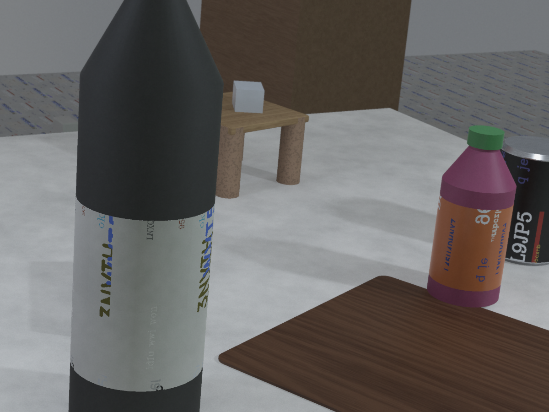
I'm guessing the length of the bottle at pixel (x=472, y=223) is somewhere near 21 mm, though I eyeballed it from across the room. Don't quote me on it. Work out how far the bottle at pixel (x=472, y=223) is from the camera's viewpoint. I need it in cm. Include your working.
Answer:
Physical size ≈ 15.6 cm
Endpoints: (460, 306), (487, 126)
Size in pixels = sqrt((487 - 460)^2 + (306 - 126)^2) = 182 px
Focal length ≈ 1200 px
Depth = focal length * physical size / size in pixels = 1200 * 15.6 / 182 = 102.9 cm
